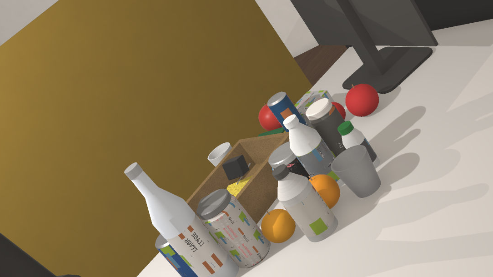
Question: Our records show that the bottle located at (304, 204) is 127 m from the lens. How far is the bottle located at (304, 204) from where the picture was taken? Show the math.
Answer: 127 m can't be right, so I'll go by the picture.
Actual size ≈ 16.4 cm
Edges: (277, 167), (328, 236)
Size in the image = √((328 - 277)² + (236 - 167)²) = 86 px
Focal length ≈ 690 px
Distance = focal length · actual size / size in the image = 690 · 16.4 / 86 = 131.6 cm
